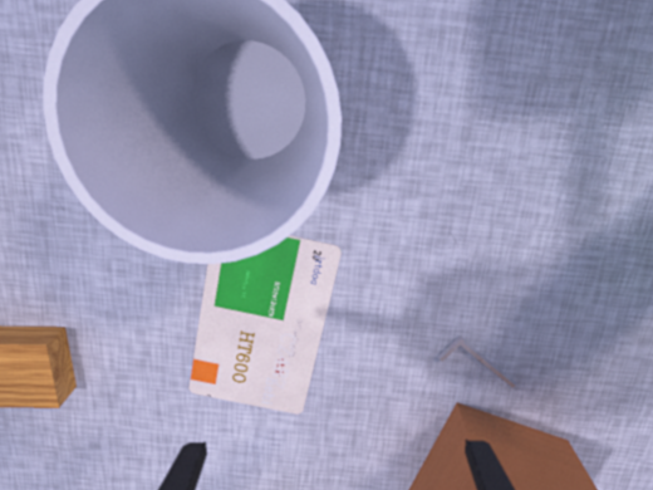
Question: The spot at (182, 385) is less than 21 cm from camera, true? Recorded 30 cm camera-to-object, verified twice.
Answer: No.

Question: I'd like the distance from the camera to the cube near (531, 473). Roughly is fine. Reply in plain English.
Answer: That's 26 cm.

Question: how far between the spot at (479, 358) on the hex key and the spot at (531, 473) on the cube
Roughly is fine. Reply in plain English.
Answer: It comes to 6 cm.

